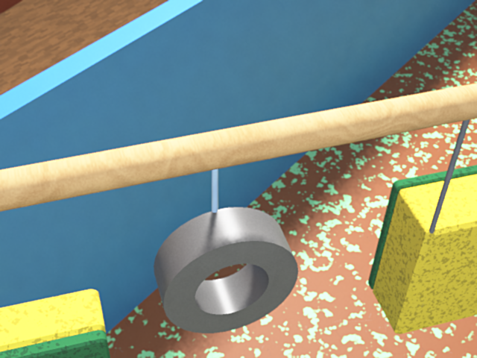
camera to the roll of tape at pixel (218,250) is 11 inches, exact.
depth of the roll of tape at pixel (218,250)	11 inches
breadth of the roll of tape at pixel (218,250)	2 inches
